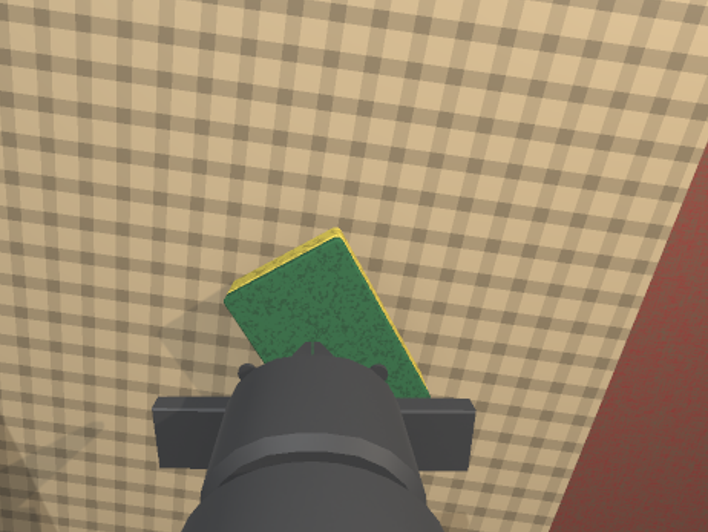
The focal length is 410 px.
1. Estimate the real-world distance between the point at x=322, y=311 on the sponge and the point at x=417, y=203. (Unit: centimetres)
Approximately 7.4cm.
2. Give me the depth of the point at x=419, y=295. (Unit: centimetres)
Approximately 23.2cm.
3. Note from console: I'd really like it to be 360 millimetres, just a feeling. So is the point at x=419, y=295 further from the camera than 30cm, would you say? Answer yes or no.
No.
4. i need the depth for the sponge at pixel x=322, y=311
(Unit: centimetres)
Approximately 20.4cm.
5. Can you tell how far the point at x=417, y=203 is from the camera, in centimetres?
Approximately 21.4cm.
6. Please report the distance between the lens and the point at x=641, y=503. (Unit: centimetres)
Approximately 118.4cm.
